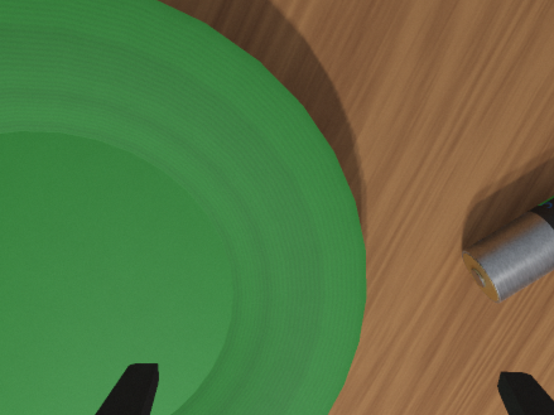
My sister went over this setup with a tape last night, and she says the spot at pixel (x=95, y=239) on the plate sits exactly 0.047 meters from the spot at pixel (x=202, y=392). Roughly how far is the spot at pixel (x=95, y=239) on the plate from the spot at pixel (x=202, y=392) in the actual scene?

0.047 meters.

